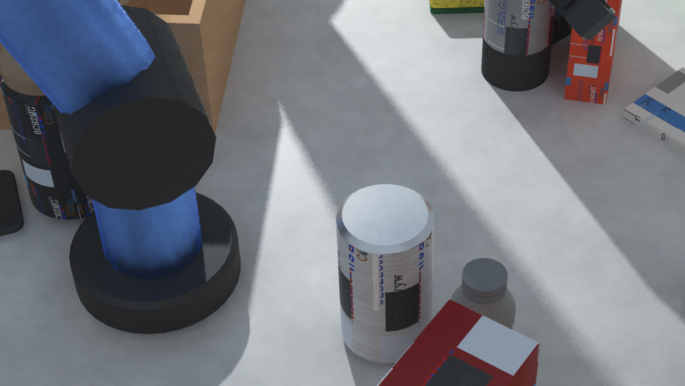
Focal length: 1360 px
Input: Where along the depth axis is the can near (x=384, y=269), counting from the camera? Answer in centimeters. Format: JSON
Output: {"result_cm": 90.3}
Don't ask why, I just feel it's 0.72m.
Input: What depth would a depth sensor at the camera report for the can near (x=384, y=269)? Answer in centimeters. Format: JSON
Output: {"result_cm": 90.3}
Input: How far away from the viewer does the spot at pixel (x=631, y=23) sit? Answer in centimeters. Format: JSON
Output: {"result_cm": 125.1}
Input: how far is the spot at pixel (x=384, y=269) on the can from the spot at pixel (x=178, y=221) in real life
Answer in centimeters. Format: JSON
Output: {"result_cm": 16.3}
